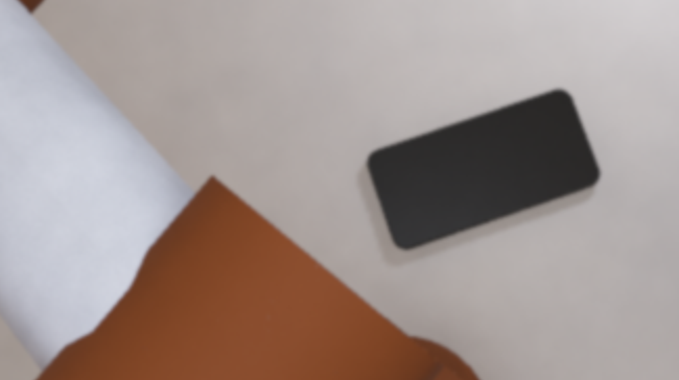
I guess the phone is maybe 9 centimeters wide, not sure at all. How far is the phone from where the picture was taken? It's about 69 centimeters away.
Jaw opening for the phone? It's about 7 centimeters across.
